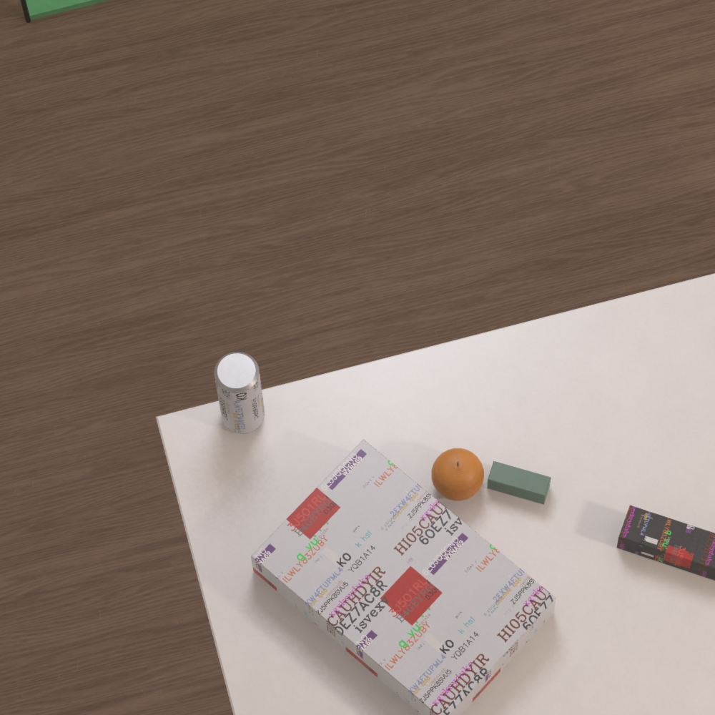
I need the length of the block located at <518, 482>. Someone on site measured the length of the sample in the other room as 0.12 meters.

Roughly 0.07 meters

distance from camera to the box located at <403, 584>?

Roughly 3.16 meters

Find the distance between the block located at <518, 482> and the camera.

Roughly 3.24 meters

